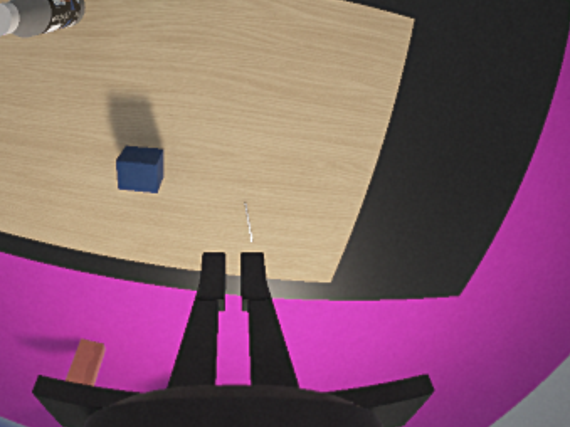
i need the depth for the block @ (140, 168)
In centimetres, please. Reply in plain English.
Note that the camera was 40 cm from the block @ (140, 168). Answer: Seen from the camera, the block @ (140, 168) lies at a depth of 40 cm.
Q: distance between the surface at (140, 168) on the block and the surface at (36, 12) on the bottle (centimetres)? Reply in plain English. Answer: Measured in 3D, the distance from the surface at (140, 168) on the block to the surface at (36, 12) on the bottle is 22.2 cm.
